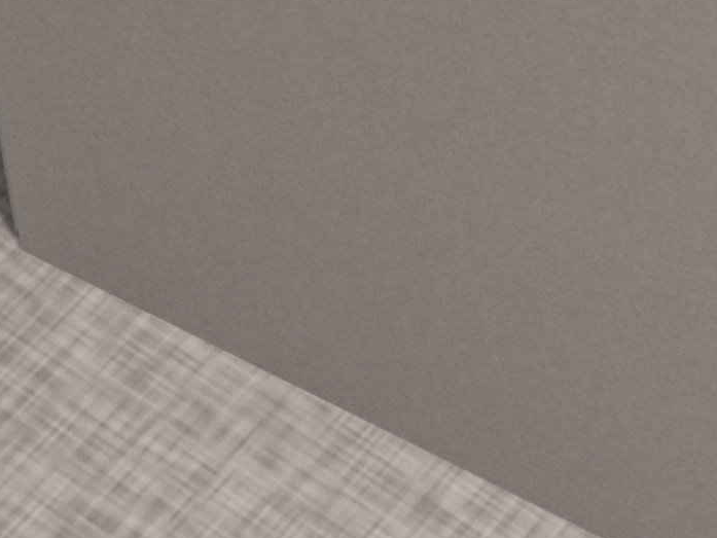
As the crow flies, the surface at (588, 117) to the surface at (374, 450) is 0.143 m.
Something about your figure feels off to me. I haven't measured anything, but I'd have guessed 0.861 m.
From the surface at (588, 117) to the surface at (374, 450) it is 0.143 m.
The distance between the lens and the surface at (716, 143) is 0.554 m.
